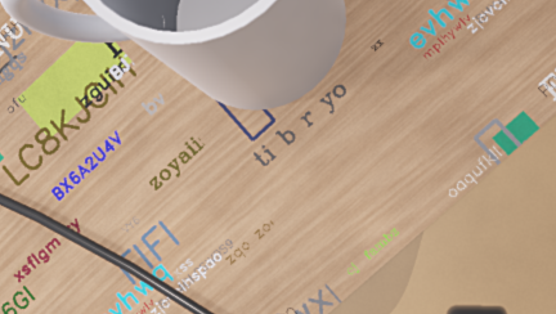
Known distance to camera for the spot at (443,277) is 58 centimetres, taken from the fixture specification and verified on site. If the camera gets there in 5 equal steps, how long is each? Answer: 11.6 centimetres
